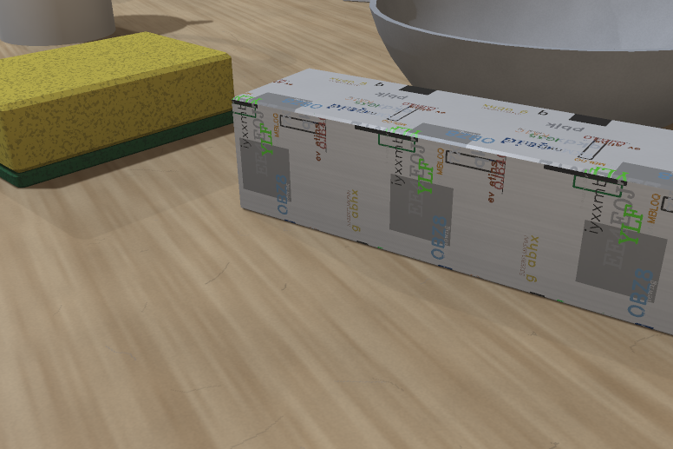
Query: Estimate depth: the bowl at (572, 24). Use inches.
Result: 15.8 inches.
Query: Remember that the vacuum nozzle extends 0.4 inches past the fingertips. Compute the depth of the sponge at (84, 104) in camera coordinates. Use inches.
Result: 11.8 inches.
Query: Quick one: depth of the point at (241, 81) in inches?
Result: 16.7 inches.
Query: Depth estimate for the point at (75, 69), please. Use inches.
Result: 12.6 inches.
